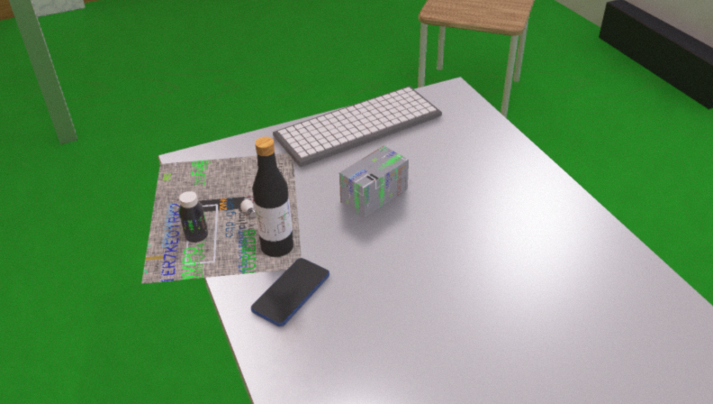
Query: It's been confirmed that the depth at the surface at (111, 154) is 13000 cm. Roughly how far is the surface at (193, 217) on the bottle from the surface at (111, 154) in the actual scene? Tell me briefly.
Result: It's about 193.2 cm.
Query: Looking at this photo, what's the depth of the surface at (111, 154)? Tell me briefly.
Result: That 13000 cm doesn't fit this picture. I'd estimate 300.1 cm.
